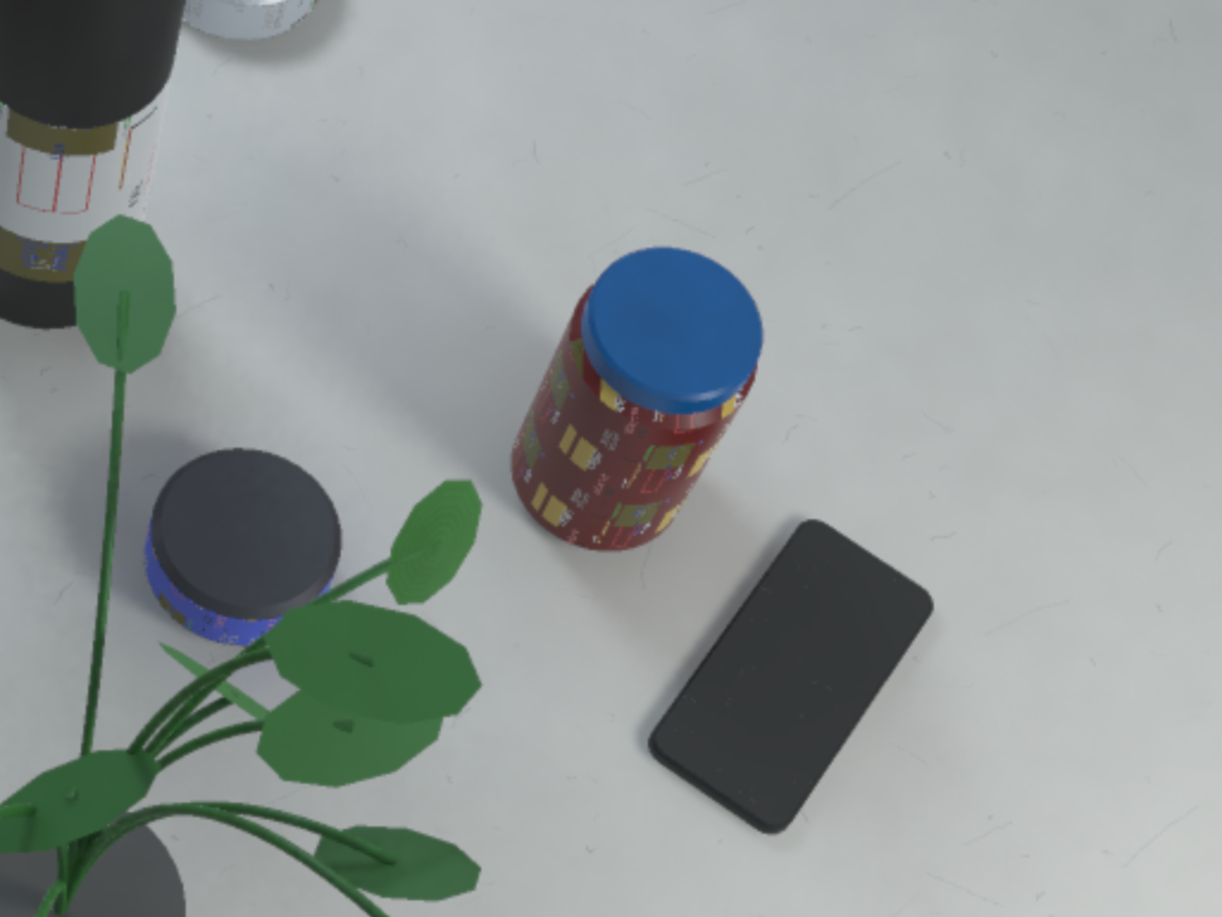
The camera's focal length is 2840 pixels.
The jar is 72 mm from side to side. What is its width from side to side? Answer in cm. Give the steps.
Real span ≈ 7.2 cm (given)
So the width is 7.2 cm.
